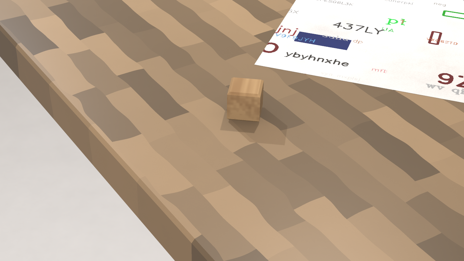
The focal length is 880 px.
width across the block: 2 centimetres
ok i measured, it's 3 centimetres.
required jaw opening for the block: 3 centimetres
